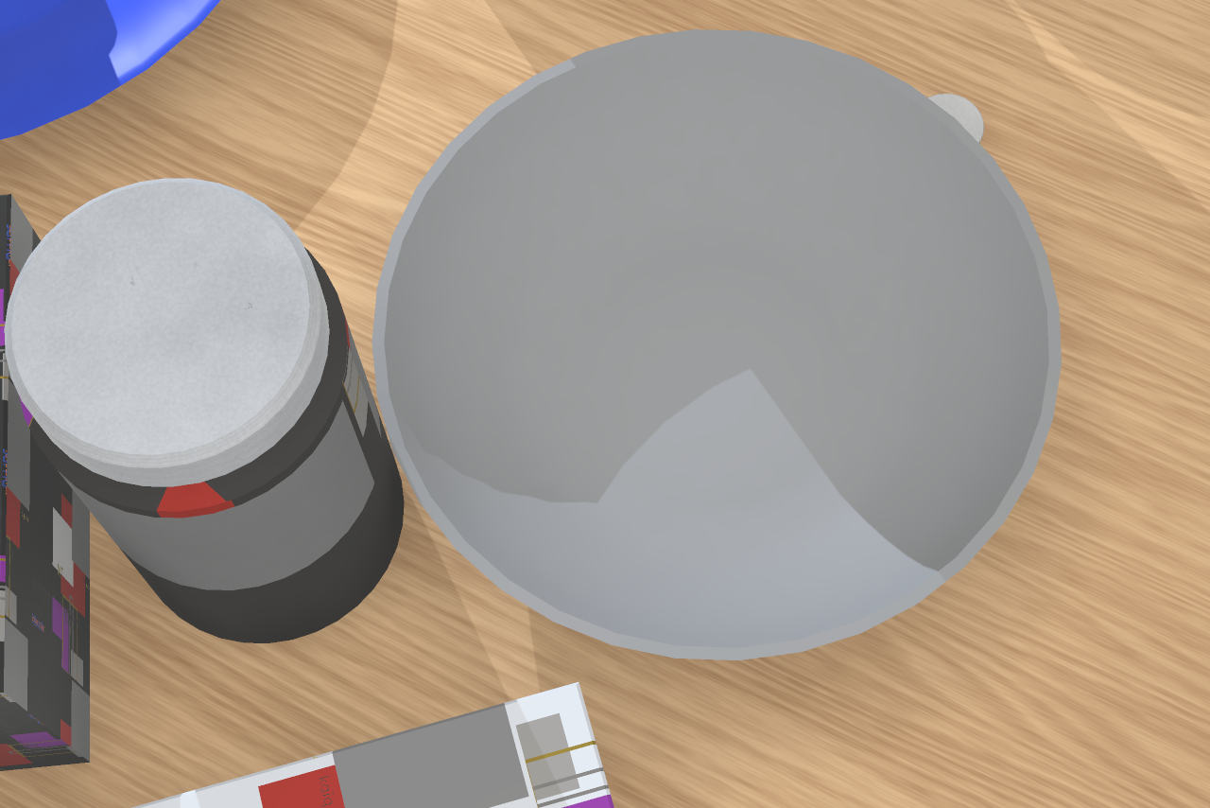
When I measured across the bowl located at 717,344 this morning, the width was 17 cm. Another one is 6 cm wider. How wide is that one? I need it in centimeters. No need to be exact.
That would be 23 cm.
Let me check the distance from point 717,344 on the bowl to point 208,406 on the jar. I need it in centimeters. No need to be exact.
18 cm
